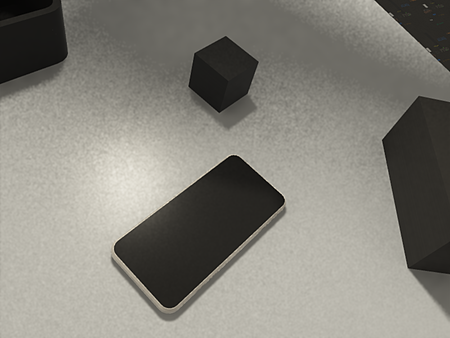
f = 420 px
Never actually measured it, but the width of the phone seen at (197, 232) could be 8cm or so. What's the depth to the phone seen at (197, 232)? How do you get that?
True size ≈ 7.0 cm
Edge pixels: (170, 199), (229, 260)
Size in the image = √((229 − 170)² + (260 − 199)²) = 85 px
Distance from the camera = focal length × true size / size in the image = 420 × 7.0 / 85 = 34.6 cm
